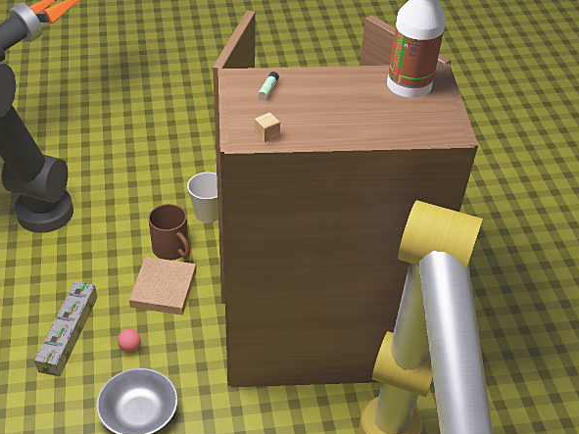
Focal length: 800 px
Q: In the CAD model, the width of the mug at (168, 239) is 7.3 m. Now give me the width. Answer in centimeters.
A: Roughly 7.3 cm. The 7.3 m figure must have the wrong number or unit.
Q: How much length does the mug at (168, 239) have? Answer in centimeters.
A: 11.5 cm.
